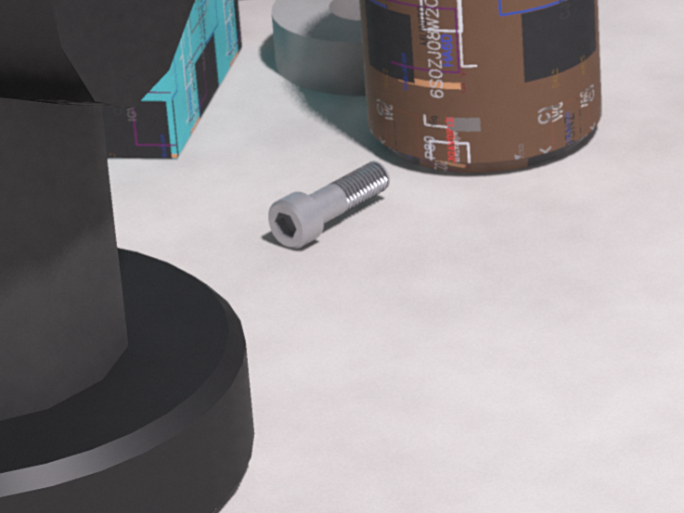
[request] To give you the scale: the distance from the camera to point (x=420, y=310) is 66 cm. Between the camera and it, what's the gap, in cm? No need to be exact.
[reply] 66
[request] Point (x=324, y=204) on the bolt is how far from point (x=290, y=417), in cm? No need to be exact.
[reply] 9
